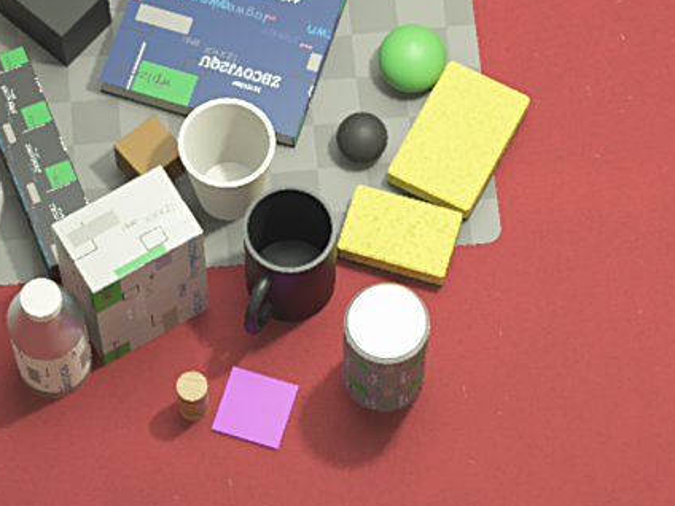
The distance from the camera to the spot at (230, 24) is 261 cm.
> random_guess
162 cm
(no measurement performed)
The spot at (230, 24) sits 261 cm from the camera.
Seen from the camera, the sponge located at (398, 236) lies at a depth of 254 cm.
